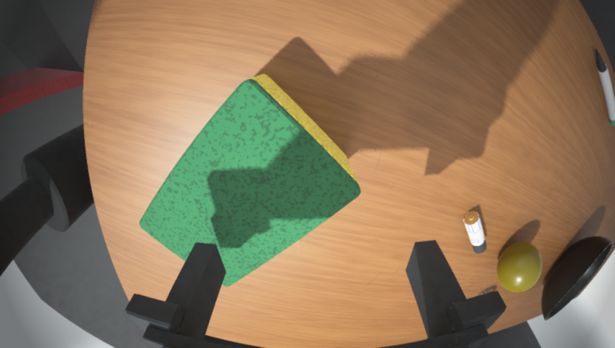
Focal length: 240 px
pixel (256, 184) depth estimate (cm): 10
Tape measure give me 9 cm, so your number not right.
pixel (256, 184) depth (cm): 9
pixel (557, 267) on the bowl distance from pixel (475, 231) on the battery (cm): 29
